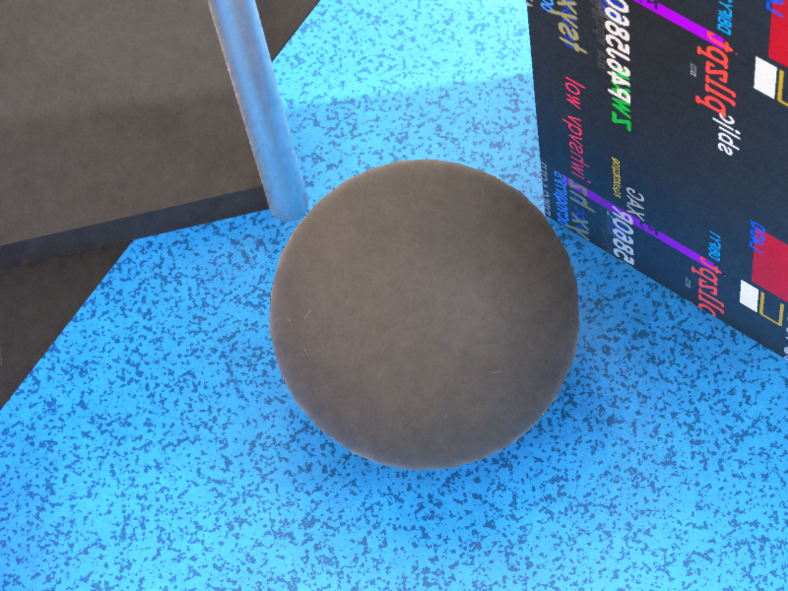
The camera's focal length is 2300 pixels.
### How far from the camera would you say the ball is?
46.1 cm, roughly.

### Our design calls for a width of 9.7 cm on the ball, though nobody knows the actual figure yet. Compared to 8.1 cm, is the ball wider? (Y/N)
N

